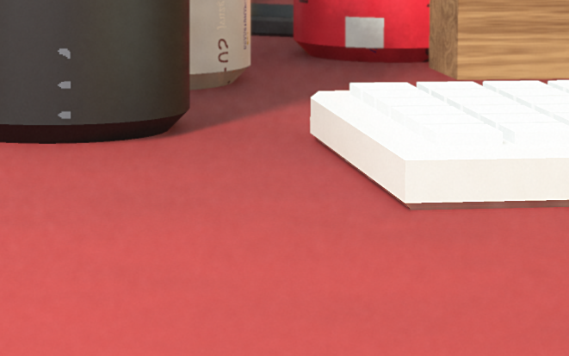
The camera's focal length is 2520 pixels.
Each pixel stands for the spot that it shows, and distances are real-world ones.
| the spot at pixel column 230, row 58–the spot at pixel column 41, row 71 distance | 6.2 inches |
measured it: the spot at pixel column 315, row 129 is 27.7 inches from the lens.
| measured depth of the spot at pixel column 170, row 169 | 25.7 inches |
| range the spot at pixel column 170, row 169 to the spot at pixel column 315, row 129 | 2.5 inches |
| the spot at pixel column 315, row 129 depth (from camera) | 27.7 inches |
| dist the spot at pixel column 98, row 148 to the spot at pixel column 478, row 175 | 5.6 inches |
